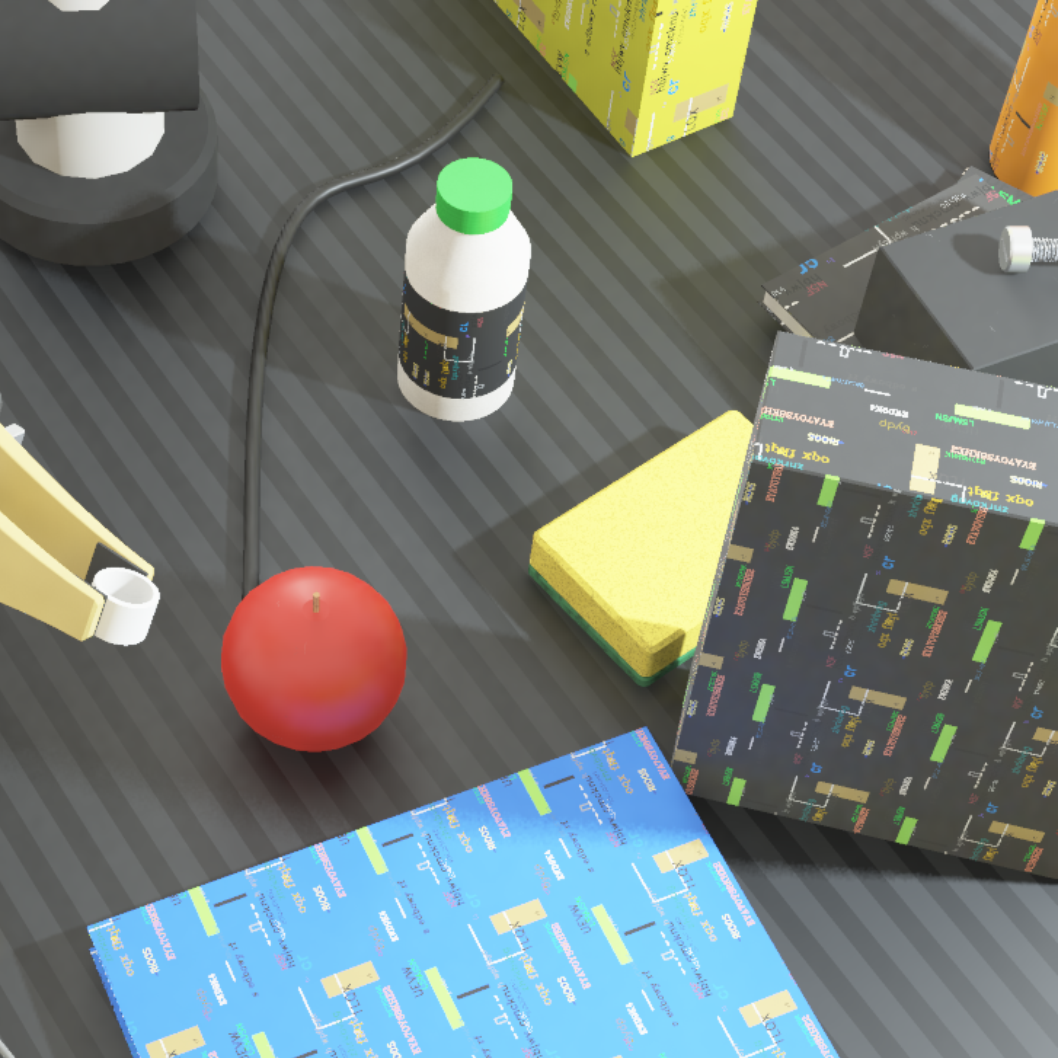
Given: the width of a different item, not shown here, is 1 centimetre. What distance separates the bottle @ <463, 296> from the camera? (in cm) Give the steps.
Physical span ≈ 5.0 cm
Endpoints: (403, 284), (524, 294)
Apparent span = √((524 - 403)² + (294 - 284)²) = 121 px
Focal length ≈ 2490 px
Distance = focal length · physical span / apparent span = 2490 · 5.0 / 121 = 102.9 cm
